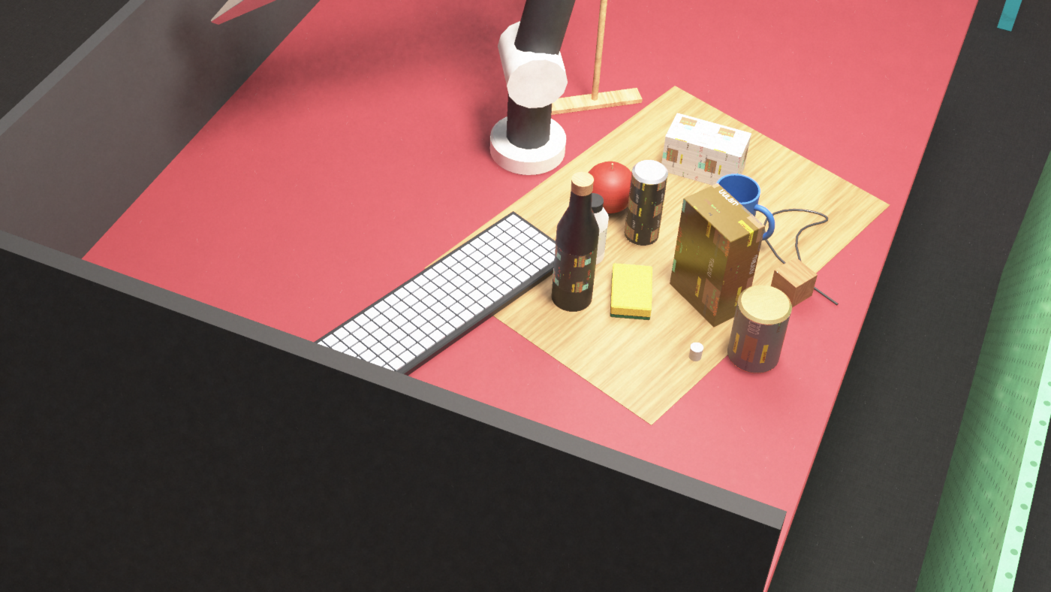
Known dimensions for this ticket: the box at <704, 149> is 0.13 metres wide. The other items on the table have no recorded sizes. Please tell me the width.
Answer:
0.13 metres
